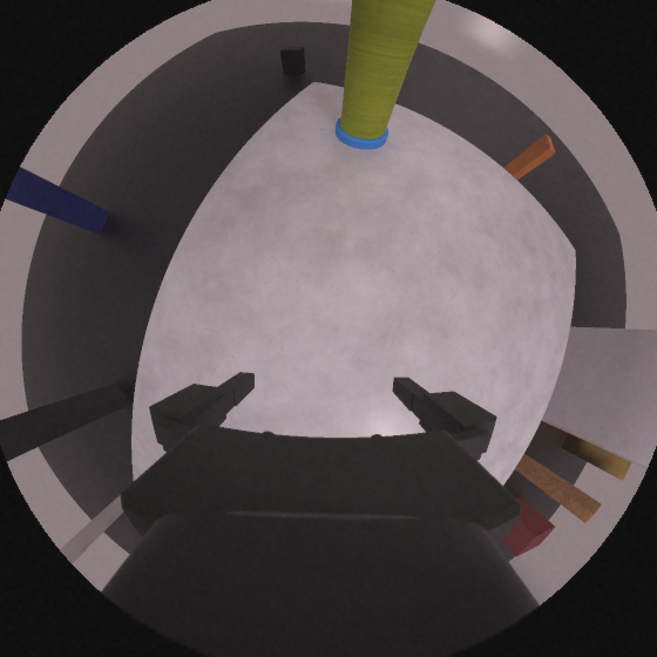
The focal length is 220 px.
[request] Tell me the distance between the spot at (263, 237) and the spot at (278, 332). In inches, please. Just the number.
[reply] 5.1
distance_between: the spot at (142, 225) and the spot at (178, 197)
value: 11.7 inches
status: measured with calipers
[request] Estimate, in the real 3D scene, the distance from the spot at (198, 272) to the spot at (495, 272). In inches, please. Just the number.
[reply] 18.2
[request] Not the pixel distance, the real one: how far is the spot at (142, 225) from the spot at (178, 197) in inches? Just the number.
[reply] 11.7
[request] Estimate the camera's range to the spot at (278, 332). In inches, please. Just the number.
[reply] 10.6
